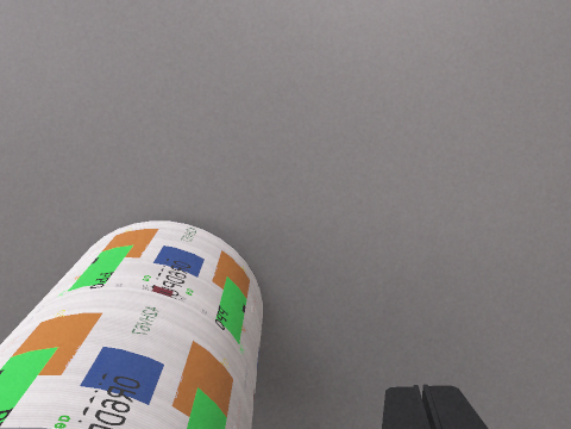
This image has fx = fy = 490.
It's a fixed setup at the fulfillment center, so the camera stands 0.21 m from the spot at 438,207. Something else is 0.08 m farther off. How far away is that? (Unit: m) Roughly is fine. 0.29 m
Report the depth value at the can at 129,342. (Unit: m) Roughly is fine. about 0.13 m
